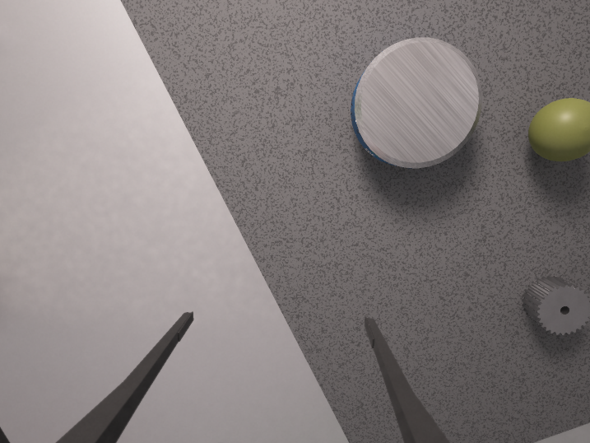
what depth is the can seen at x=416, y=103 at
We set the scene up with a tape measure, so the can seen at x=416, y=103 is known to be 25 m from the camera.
Roughly 25 centimetres. The 25 m figure must have the wrong number or unit.

